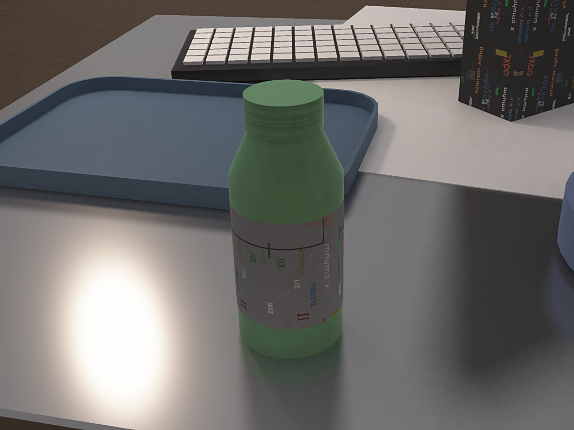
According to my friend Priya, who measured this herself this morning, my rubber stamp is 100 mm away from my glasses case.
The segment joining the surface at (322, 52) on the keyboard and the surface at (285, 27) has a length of 96 mm.
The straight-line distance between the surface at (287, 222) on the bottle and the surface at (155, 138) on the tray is 259 mm.
